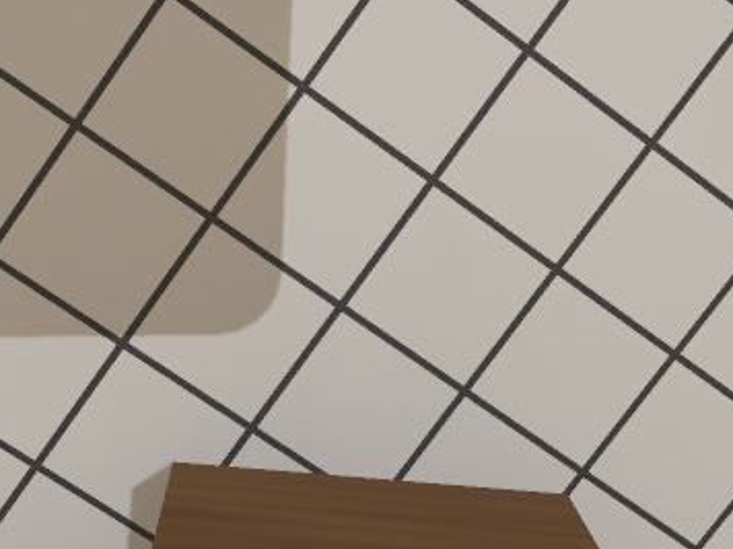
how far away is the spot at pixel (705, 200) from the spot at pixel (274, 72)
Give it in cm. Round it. Approx. 4 centimeters.
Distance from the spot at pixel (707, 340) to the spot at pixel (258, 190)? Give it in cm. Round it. Approx. 5 centimeters.
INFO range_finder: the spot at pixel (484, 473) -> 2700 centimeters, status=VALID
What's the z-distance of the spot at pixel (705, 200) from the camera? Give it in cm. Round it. Approx. 13 centimeters.
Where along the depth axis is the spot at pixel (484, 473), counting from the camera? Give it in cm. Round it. It looks closer to 13 centimeters, so I'd double-check that 2700 centimeters.
